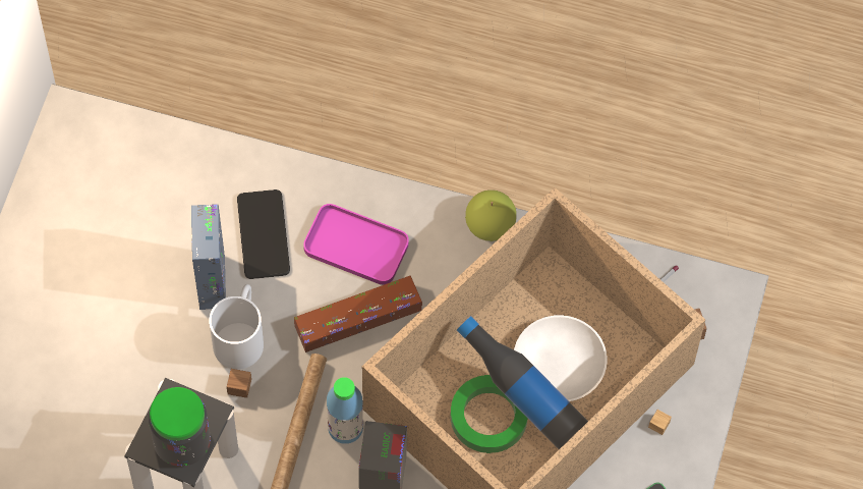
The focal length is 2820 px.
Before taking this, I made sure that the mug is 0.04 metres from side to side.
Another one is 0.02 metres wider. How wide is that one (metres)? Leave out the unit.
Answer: 0.06
